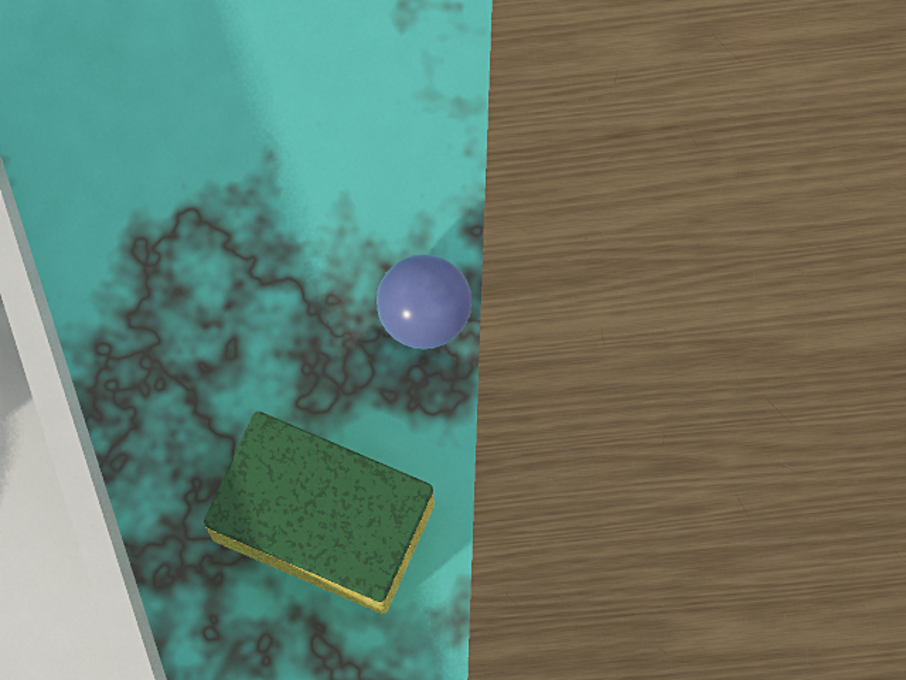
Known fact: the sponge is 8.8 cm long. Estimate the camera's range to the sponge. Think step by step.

True size ~ 8.8 cm (your figure)
Edges: (226, 471), (412, 551)
Size in the image = sqrt((412 - 226)**2 + (551 - 471)**2) = 202 px
Focal length ~ 2710 px
Distance = focal length * true size / size in the image = 2710 * 8.8 / 202 = 118.1 cm
